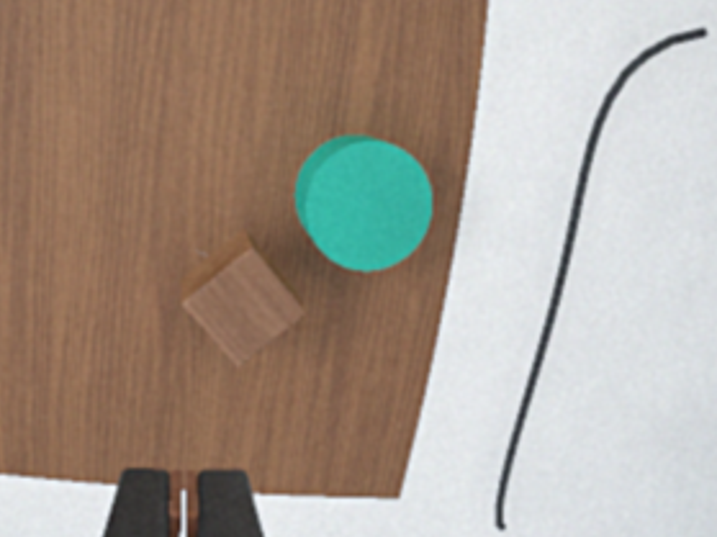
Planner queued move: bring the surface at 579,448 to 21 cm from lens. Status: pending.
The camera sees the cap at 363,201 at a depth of 32.2 cm.
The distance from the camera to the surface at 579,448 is 43.2 cm.
